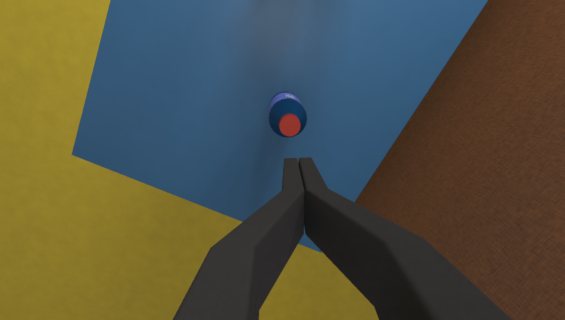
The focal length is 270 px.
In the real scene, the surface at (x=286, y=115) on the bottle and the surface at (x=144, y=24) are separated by 0.305 m, point to point.
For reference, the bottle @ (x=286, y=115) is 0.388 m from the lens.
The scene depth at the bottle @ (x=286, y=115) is 0.388 m.
